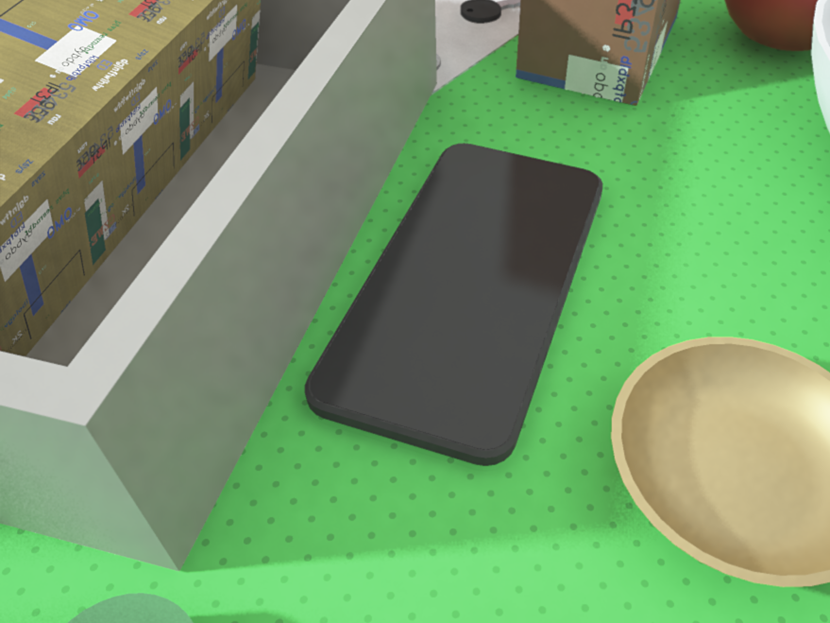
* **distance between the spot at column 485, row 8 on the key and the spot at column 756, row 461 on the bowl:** 0.301 metres
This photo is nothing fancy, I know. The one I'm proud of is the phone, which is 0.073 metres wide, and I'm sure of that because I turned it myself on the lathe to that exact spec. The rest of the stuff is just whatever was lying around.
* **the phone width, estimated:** 0.073 metres
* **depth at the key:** 0.439 metres
